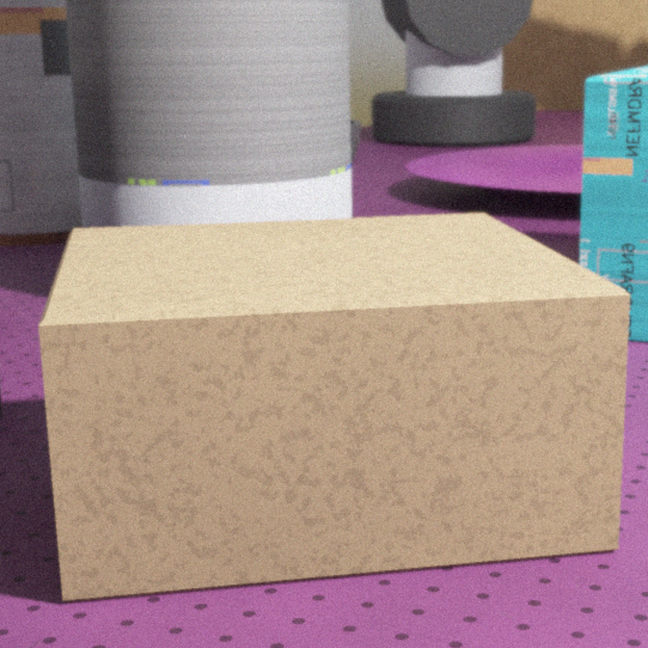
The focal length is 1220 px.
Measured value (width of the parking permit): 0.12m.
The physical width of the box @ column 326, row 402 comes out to 0.09m.
